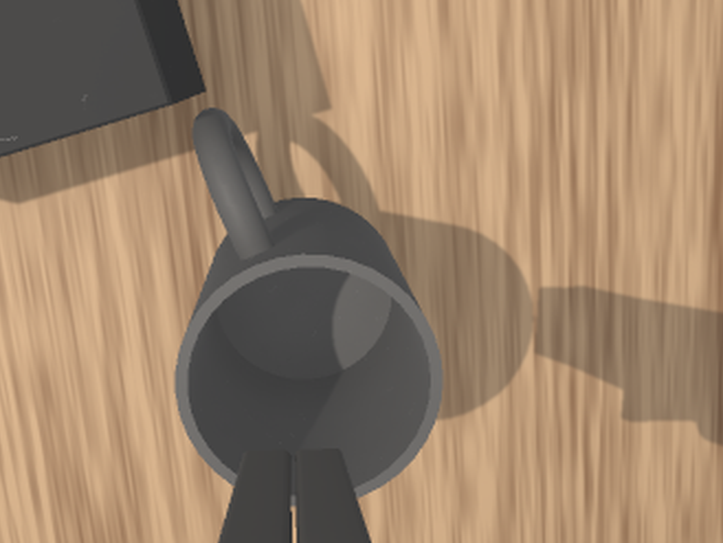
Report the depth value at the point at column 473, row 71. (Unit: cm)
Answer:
29.5 cm
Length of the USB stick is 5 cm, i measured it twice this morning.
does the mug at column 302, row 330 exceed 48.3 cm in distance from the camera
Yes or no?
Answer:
no
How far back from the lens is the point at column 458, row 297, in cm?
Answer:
31.2 cm
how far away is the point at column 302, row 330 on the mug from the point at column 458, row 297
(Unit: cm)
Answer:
5.4 cm
